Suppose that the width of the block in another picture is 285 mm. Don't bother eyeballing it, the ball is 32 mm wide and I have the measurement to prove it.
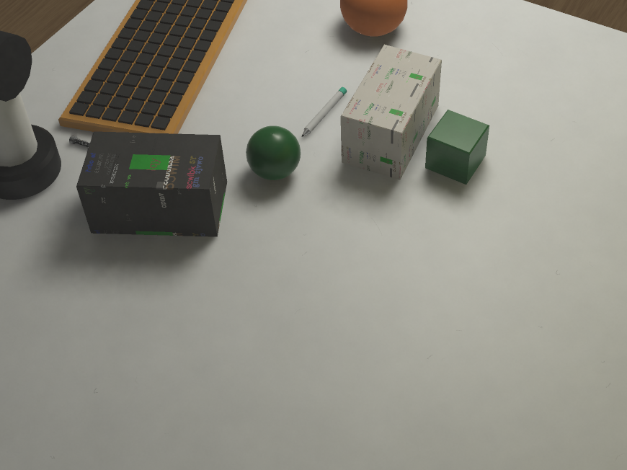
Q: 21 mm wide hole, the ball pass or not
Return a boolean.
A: False
